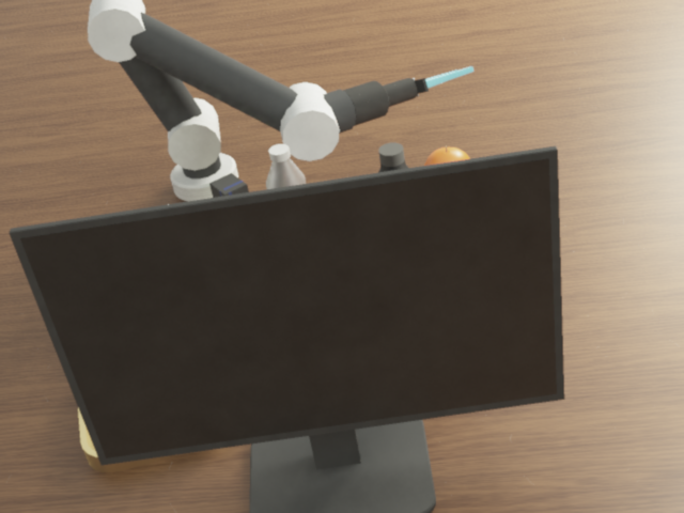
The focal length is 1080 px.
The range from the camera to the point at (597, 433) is 131 cm.
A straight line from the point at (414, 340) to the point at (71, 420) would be 54 cm long.
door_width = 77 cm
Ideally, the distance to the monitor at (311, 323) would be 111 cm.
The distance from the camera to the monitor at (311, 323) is 116 cm.
